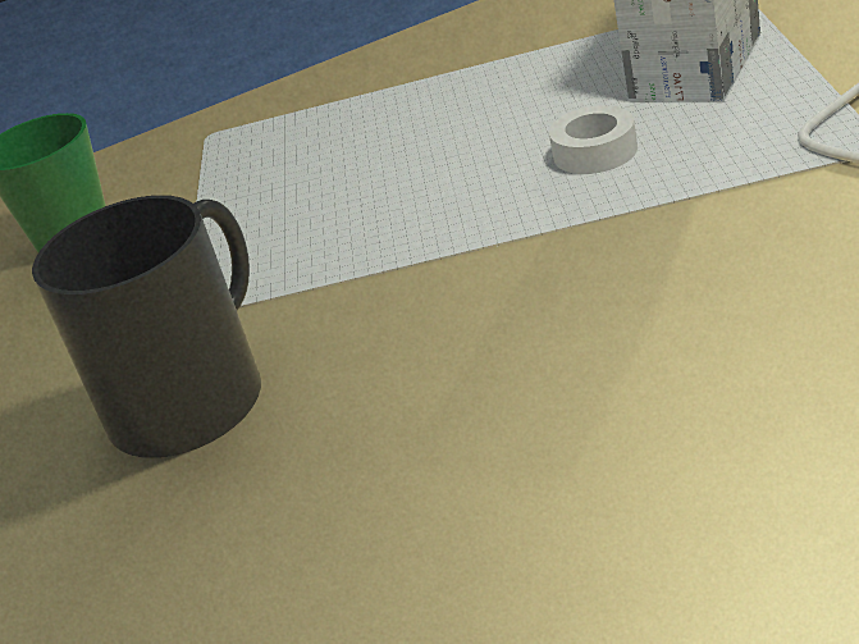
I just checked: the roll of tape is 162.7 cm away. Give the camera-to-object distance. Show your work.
Depth ~ 162.7 cm (from the question)
So the depth is 162.7 cm.
